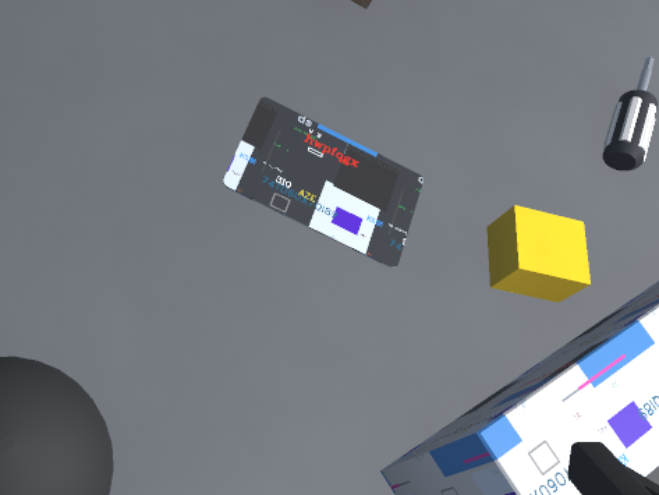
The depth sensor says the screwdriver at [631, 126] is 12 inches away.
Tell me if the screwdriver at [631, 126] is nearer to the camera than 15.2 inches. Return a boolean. true
